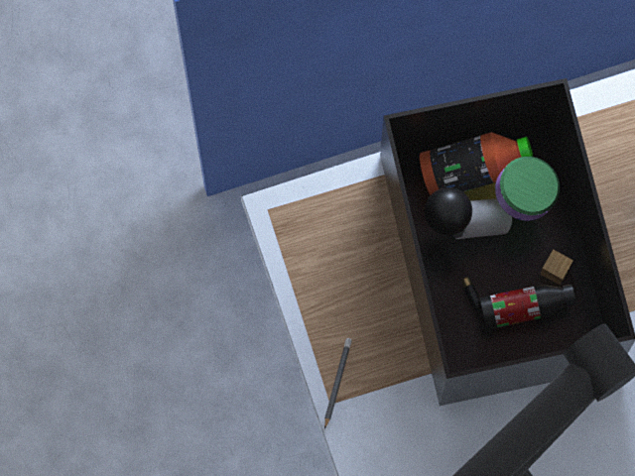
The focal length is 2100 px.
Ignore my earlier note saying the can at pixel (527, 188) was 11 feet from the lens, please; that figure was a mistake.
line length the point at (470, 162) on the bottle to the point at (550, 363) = 1 foot.
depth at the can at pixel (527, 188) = 10 feet.
